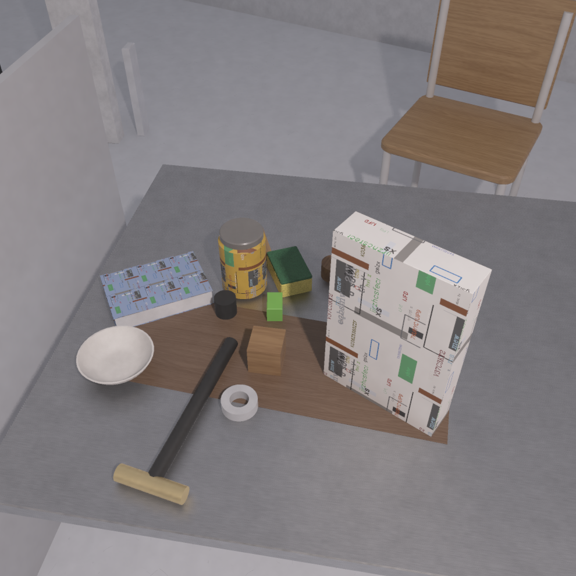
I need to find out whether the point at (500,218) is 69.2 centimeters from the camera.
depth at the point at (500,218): 138.4 centimeters
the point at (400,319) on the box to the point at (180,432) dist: 38 centimeters
